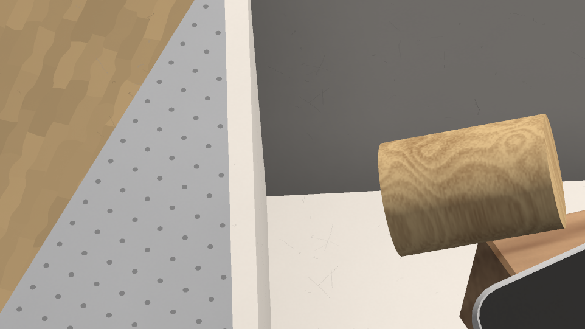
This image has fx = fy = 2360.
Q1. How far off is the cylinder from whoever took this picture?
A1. approx. 61.8 cm

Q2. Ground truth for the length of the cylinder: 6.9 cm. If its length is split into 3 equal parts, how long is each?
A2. 2.3 cm

